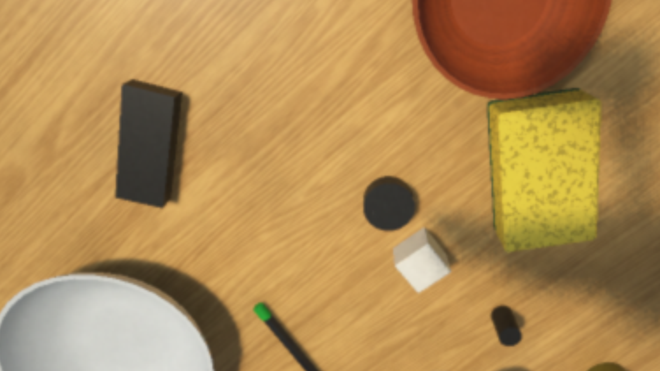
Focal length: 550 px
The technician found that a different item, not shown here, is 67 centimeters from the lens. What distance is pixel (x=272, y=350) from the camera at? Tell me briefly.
Roughly 42.1 centimeters.
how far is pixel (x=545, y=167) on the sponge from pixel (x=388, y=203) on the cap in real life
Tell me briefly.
I'd say 9.9 centimeters.
